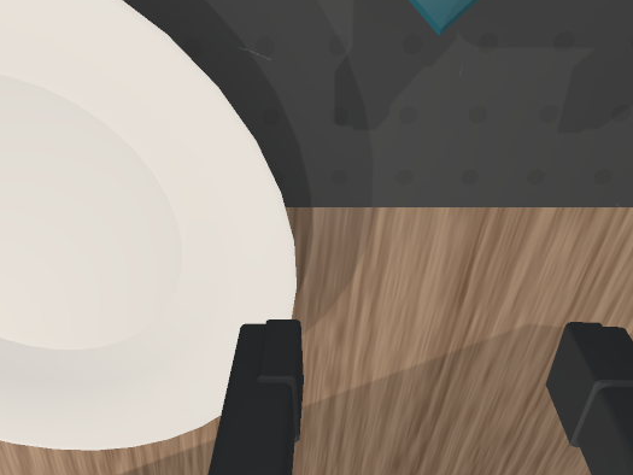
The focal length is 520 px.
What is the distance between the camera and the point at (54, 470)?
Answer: 341mm
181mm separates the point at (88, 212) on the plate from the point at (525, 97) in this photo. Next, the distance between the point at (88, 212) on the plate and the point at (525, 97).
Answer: 181mm
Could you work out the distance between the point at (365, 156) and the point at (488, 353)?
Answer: 127mm
